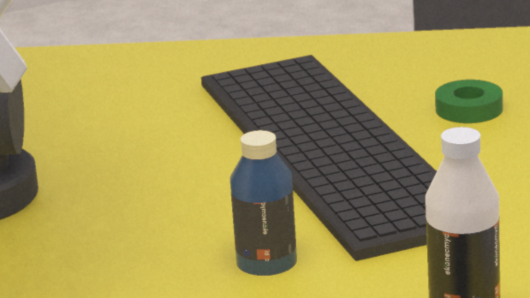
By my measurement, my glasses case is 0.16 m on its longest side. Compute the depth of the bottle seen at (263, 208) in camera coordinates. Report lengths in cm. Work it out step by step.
True size ≈ 12.7 cm
Endpoints: (257, 131), (267, 275)
Size in pixels = √((267 − 257)² + (275 − 131)²) = 144 px
Focal length ≈ 1820 px
Distance from the camera = focal length × true size / size in pixels = 1820 × 12.7 / 144 = 160.5 cm
